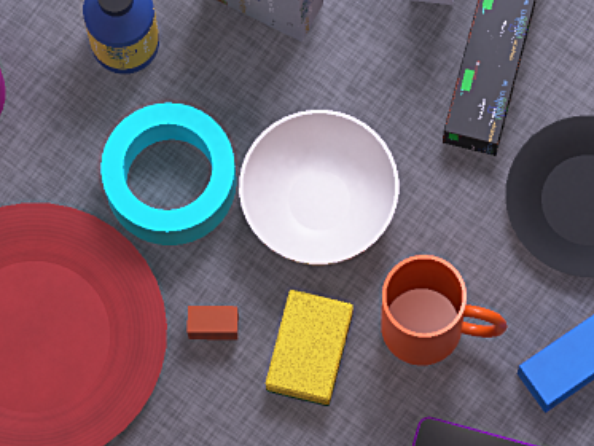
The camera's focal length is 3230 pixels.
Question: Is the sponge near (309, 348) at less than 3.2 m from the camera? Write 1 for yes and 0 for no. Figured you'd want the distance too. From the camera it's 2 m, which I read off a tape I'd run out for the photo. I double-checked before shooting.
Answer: 1.

